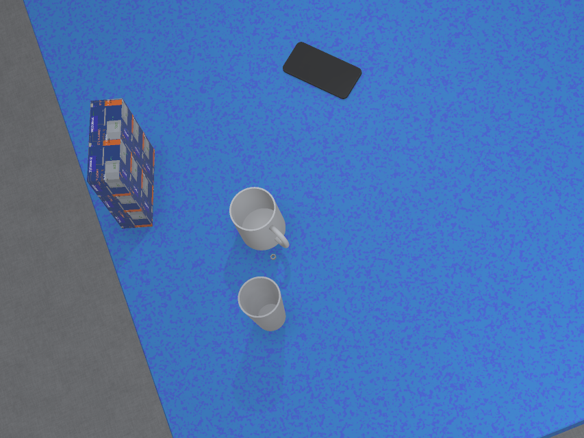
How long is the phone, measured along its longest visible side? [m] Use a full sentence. Along its longest axis, the phone measures 0.14 m.
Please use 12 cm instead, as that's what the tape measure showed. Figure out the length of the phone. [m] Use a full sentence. The longest visible dimension of the phone is 0.12 m.
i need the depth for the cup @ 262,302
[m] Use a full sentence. The distance between the lens and the cup @ 262,302 is 2.58 m.
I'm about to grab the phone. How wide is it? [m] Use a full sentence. The physical width of the phone comes out to 0.06 m.
